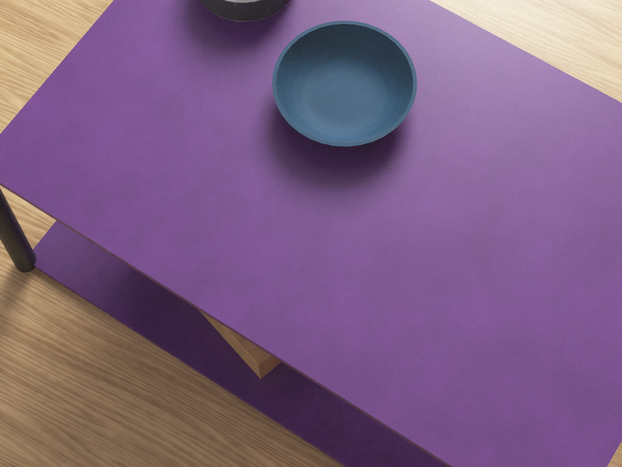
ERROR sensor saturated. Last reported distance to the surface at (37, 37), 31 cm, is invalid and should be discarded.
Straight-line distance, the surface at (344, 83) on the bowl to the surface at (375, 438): 29.7 cm.
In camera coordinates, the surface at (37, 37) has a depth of 125.8 cm.
